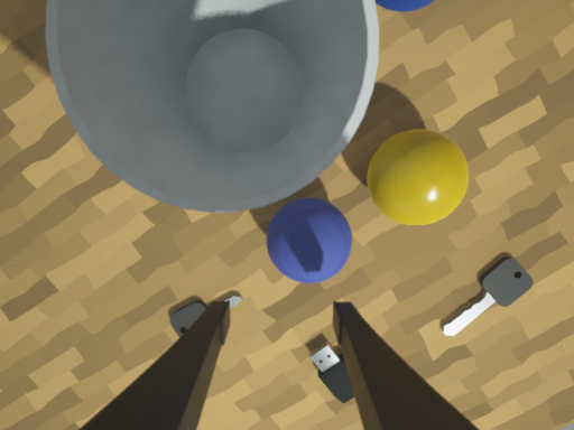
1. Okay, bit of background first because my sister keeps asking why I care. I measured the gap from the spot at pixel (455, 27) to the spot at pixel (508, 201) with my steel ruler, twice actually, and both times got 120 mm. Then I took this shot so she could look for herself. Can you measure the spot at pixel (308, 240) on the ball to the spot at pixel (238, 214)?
69 mm
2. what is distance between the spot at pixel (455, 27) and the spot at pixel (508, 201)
120 mm
